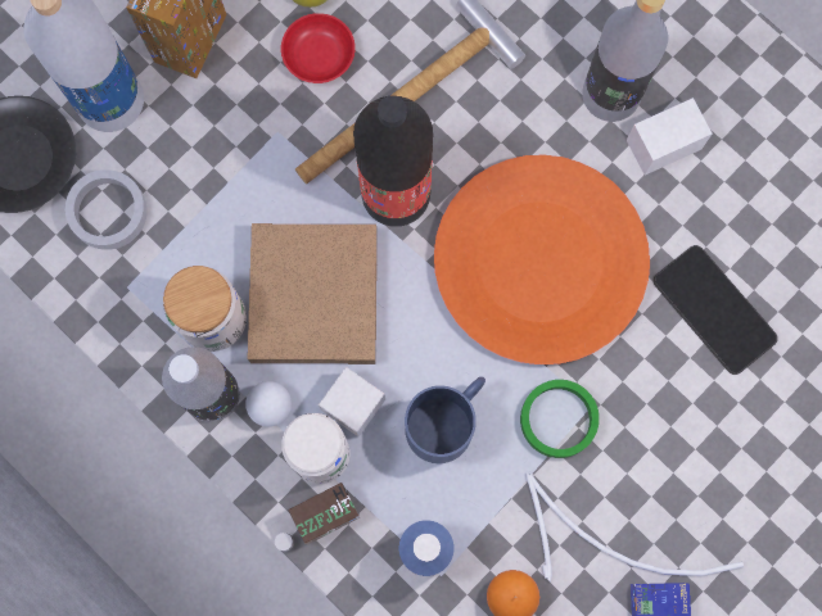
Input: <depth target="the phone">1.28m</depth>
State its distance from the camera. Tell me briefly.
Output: According to the information above, 1.28m.
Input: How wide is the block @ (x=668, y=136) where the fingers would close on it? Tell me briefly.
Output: 0.05m wide.
